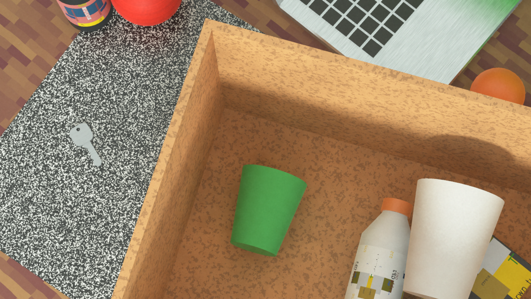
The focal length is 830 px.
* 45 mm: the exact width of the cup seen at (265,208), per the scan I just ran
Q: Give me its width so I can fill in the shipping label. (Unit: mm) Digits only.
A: 45
